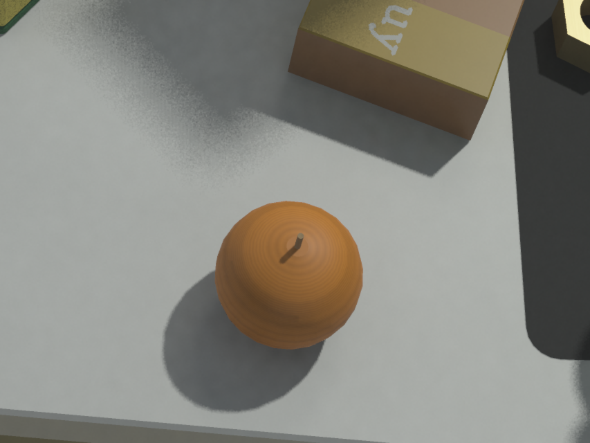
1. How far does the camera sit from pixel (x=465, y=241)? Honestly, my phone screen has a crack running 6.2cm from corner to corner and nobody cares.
About 81.6cm.
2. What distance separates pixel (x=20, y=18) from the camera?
About 83.5cm.
